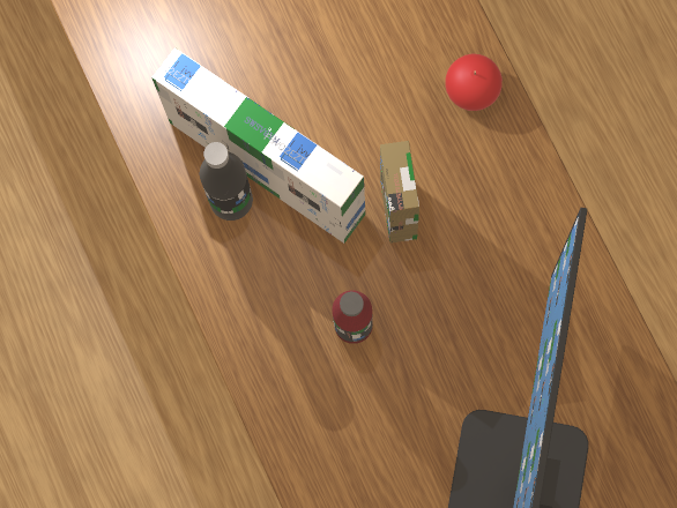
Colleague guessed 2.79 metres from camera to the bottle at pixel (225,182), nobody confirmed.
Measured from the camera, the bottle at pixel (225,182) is 2.31 metres away.
